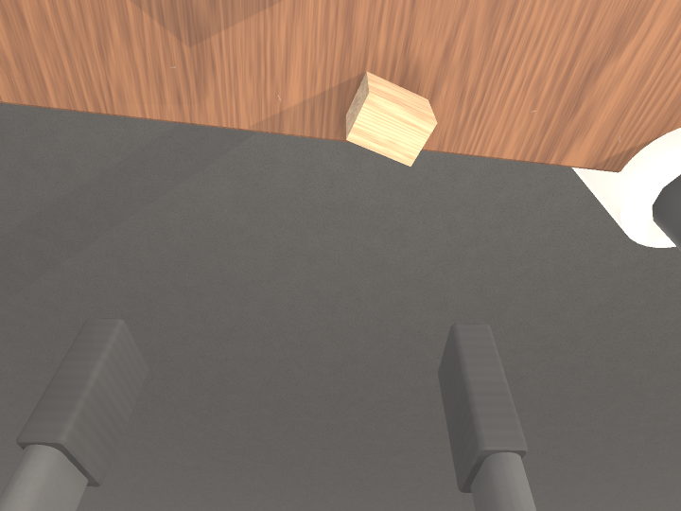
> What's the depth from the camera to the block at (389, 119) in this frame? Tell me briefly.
It's roughly 23.8 cm from the lens.
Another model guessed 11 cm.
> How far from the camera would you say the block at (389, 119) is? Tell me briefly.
Its depth is about 23.8 cm.
